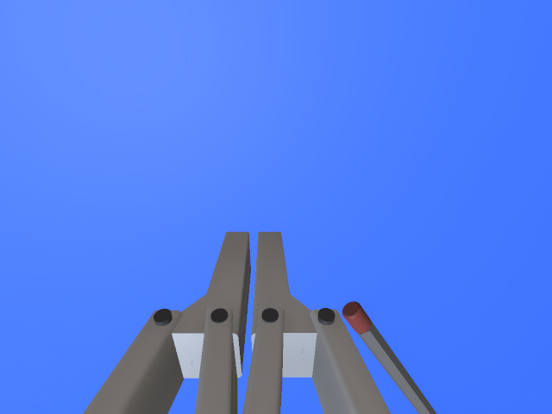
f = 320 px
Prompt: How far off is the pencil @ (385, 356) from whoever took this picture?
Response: ~16.5cm

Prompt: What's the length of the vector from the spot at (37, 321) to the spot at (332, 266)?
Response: ~14.6cm

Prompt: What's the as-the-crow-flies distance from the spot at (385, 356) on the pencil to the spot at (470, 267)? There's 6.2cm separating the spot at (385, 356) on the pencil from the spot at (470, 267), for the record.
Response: 6.2cm

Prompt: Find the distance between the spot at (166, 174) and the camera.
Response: ~11.9cm

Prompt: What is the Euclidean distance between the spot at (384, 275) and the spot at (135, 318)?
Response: ~12.3cm

